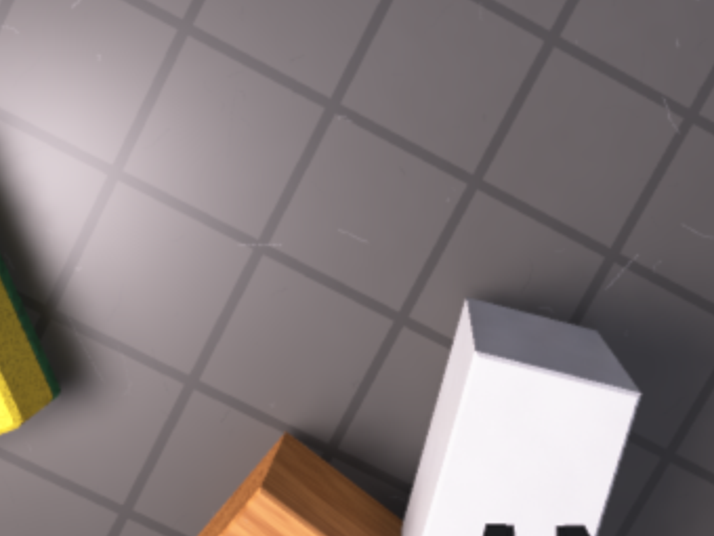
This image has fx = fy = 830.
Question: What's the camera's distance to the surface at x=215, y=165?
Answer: Looks like 31.4 cm.

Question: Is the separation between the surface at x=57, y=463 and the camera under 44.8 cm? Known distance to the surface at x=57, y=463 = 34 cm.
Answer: Yep

